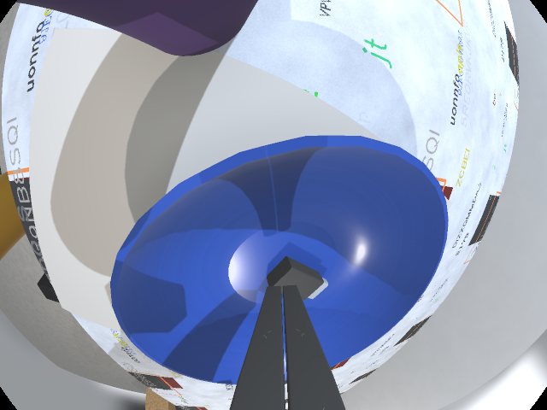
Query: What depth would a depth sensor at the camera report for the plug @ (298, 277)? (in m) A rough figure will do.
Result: Approx. 0.13 meters
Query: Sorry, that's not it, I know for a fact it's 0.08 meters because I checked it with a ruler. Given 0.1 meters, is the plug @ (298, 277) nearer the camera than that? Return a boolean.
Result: True
